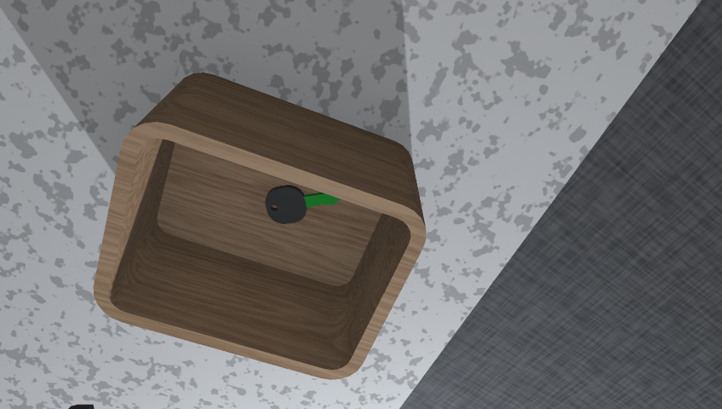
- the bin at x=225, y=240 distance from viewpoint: 13.3in
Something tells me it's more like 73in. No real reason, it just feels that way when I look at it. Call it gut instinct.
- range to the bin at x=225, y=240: 13.3in
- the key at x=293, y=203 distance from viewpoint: 12.6in
